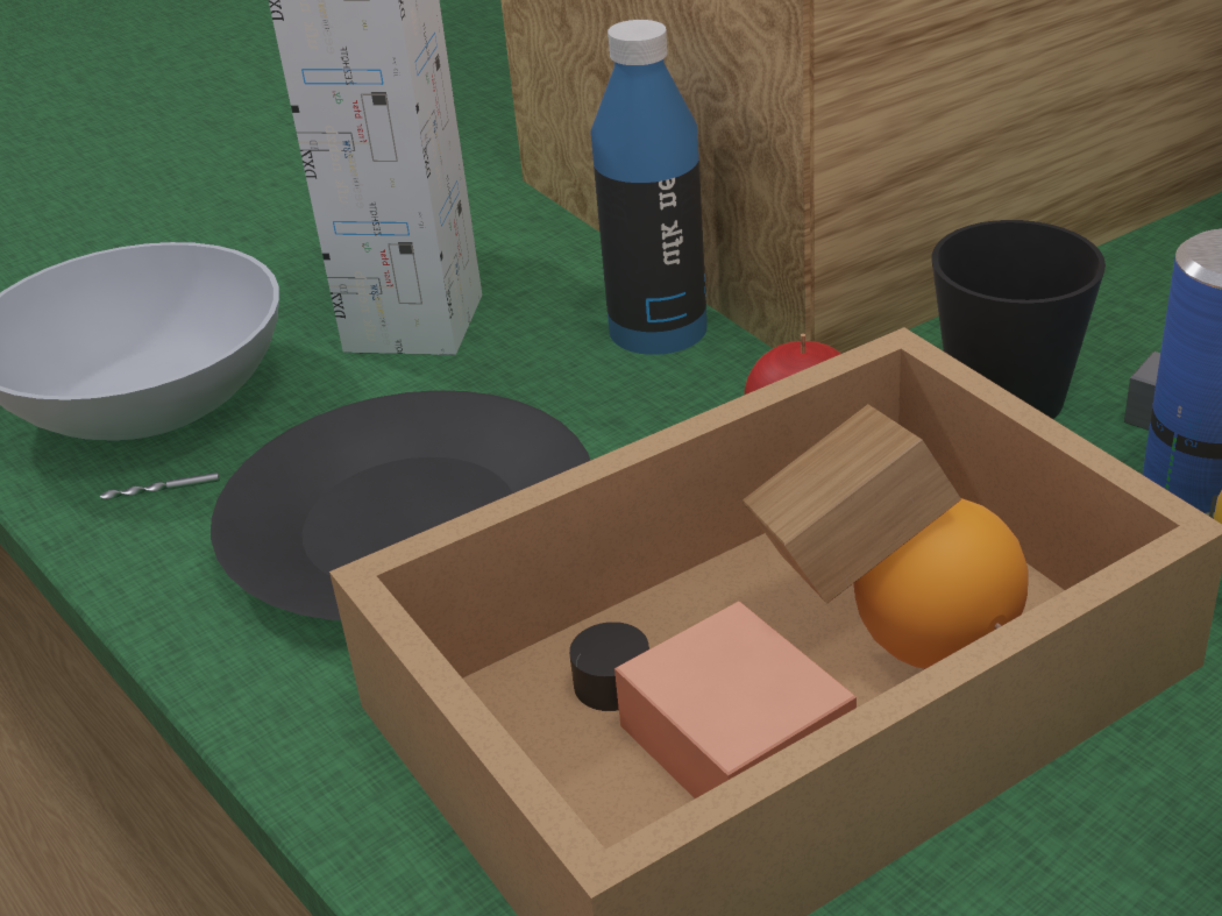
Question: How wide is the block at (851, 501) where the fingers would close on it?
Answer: 0.071 meters

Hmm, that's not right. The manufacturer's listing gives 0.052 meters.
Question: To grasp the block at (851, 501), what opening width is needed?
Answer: 0.052 meters

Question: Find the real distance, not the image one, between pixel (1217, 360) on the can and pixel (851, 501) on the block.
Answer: 0.144 meters

